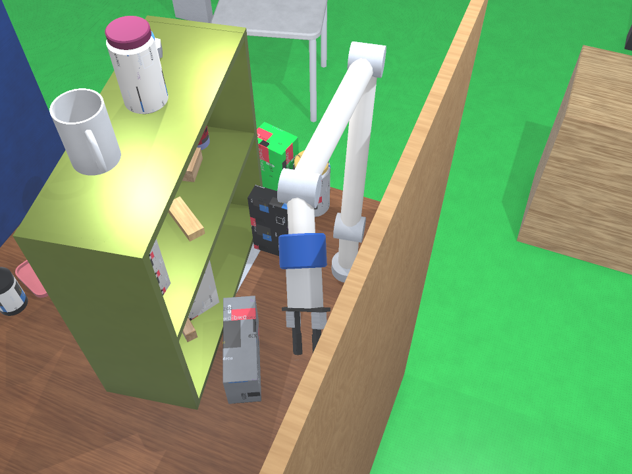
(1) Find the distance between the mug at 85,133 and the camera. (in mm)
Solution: Depth: 894 mm.
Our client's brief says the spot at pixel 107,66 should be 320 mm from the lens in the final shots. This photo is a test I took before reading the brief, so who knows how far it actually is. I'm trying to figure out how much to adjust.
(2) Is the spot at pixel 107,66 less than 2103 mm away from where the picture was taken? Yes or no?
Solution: No
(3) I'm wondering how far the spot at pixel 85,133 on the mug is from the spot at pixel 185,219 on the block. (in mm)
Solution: Just about 331 mm.
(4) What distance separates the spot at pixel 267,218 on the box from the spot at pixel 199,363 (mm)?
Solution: Estimated: 324 mm.
